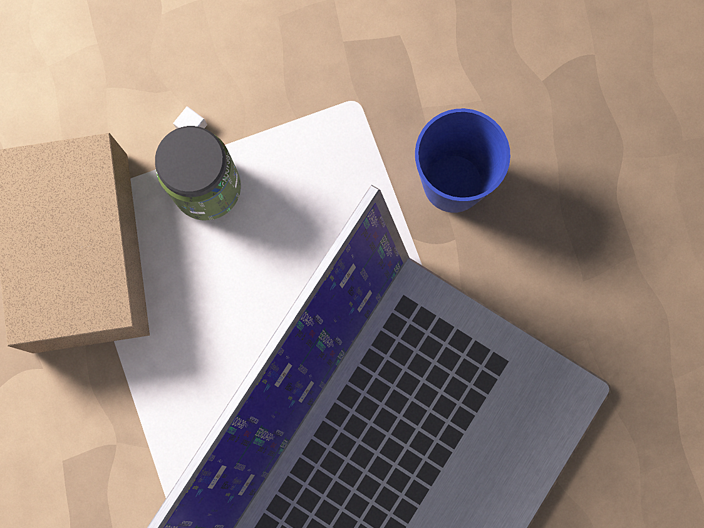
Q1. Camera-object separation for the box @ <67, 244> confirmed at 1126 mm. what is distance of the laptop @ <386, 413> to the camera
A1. 1169 mm.

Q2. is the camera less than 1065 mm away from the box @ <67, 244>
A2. No.

